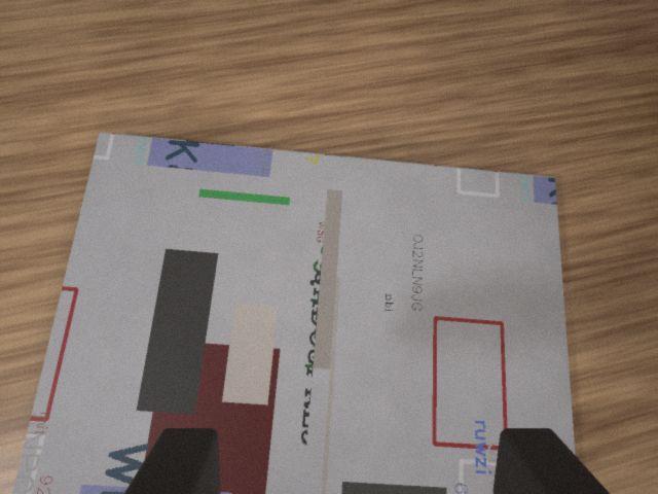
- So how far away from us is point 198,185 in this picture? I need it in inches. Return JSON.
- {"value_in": 6.9}
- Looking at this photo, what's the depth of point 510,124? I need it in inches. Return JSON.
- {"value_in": 8.2}
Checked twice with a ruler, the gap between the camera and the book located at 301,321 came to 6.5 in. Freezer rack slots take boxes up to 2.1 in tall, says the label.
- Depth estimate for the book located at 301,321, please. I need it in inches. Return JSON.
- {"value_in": 6.5}
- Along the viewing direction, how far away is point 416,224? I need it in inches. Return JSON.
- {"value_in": 7}
